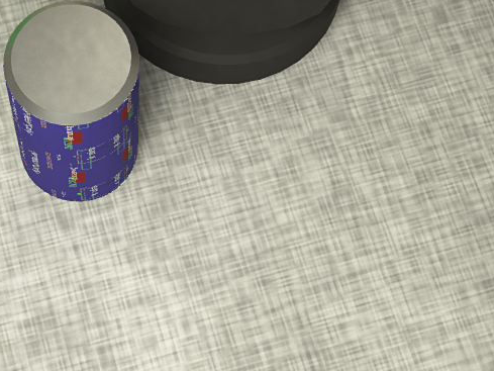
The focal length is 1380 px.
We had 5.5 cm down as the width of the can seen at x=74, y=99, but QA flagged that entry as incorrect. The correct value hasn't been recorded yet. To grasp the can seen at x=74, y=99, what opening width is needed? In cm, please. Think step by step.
Distance ≈ 67.0 cm
Edge pixels: (9, 101), (138, 101)
Size in the image = 138 − 9 = 129 px
Actual size = distance × size in the image ÷ focal length = 67.0 × 129 ÷ 1380 = 6.3 cm
